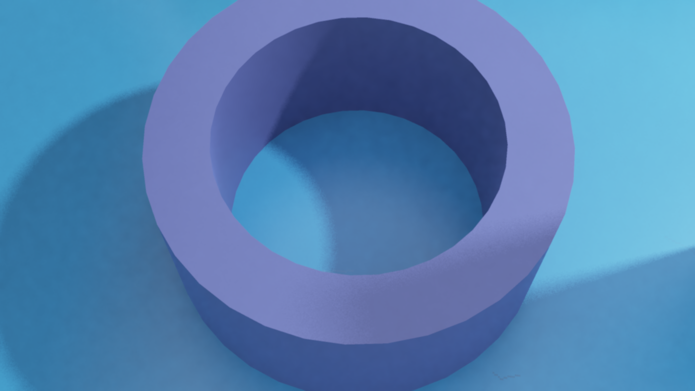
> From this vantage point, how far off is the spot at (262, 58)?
Approximately 10 inches.
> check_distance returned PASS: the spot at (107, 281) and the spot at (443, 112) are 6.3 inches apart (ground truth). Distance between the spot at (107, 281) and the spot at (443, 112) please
6.3 inches.
